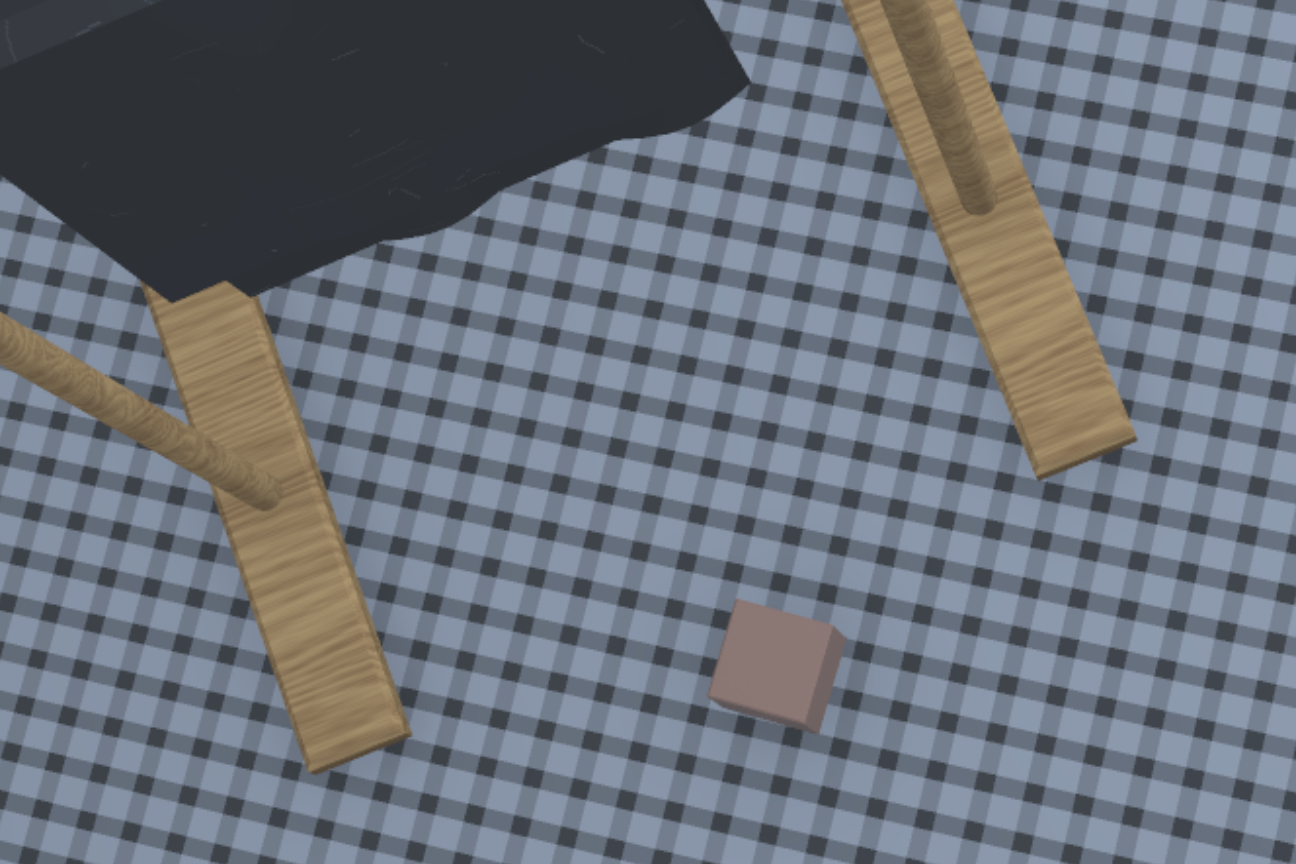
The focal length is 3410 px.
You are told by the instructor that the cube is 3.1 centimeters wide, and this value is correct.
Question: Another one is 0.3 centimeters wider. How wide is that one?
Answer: 3.4 centimeters

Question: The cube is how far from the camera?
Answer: around 91.5 centimeters

